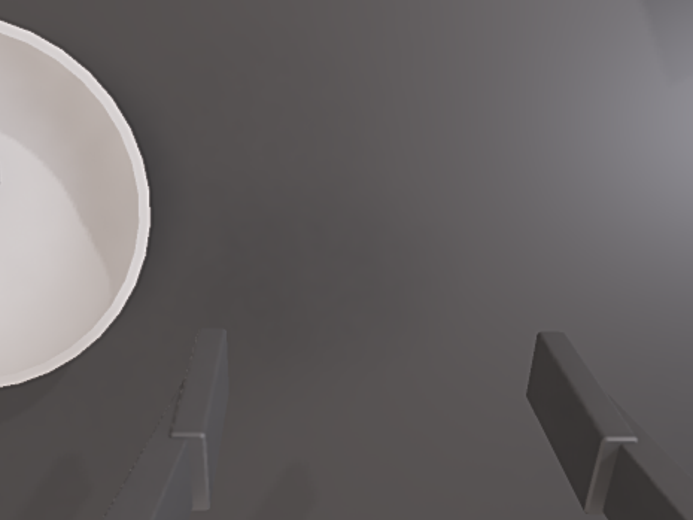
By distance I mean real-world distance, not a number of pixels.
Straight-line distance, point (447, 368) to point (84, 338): 12.1 centimeters.
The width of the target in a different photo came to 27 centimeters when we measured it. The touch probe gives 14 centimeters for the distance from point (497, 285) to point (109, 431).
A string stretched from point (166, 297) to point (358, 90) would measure 9.2 centimeters.
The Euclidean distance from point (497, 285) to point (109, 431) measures 14 centimeters.
